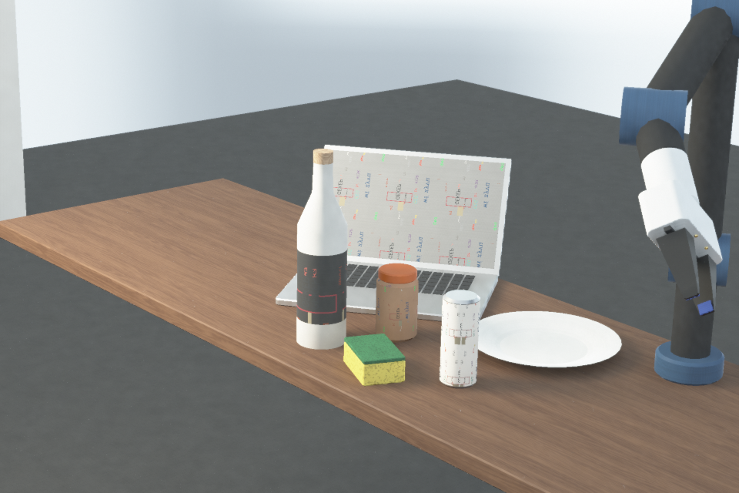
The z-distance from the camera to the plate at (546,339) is 2.31 m.
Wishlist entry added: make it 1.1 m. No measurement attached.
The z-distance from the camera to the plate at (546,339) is 2.31 m.
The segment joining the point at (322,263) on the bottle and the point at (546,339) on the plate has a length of 0.38 m.
